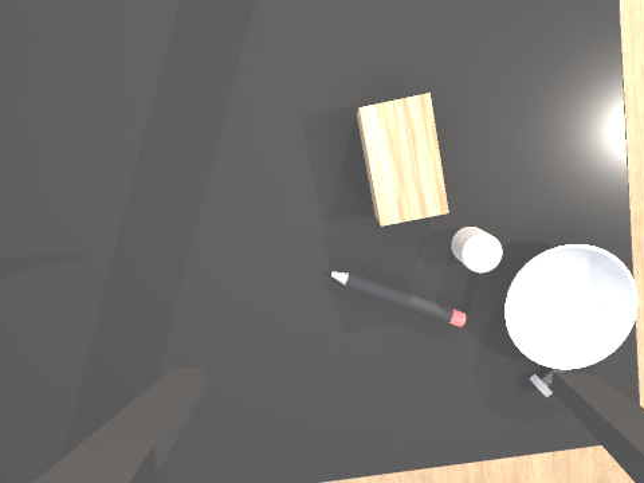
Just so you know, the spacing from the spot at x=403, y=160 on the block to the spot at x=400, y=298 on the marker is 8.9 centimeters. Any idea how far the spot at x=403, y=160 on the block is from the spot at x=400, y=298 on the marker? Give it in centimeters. 8.9 centimeters
